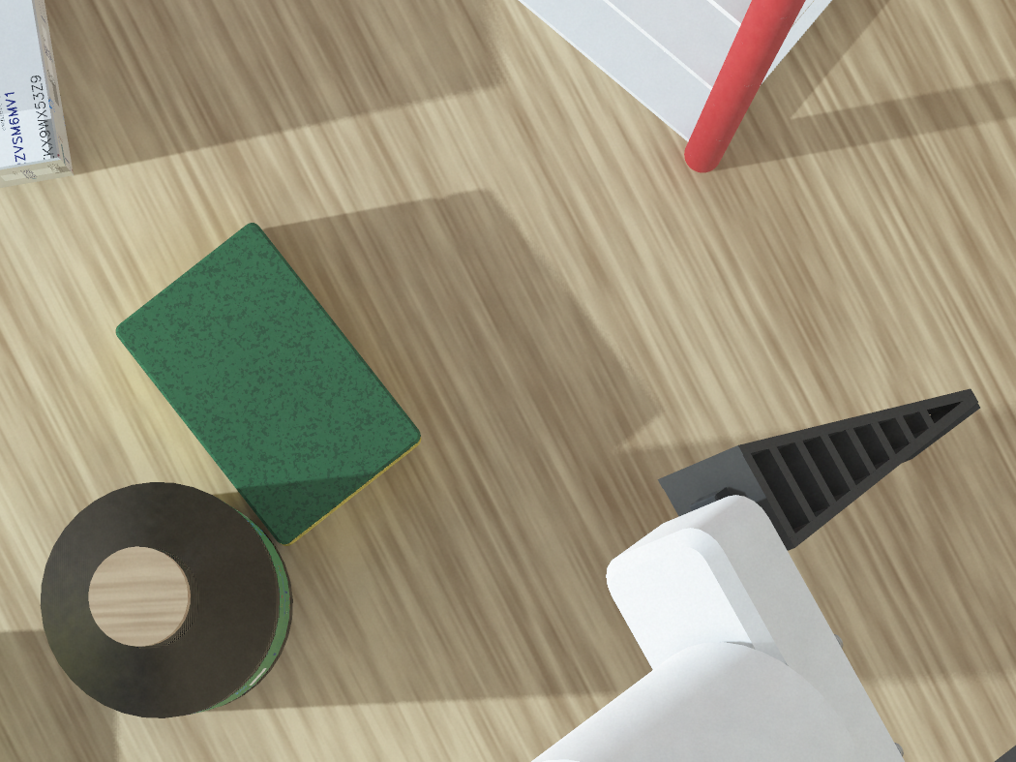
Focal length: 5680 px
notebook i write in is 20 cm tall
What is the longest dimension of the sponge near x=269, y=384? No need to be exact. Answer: I'd put the sponge near x=269, y=384 at 10 cm.
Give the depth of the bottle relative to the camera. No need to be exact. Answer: The bottle sits about 171 cm away.
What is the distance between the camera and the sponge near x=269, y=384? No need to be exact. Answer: The camera is 198 cm from the sponge near x=269, y=384.
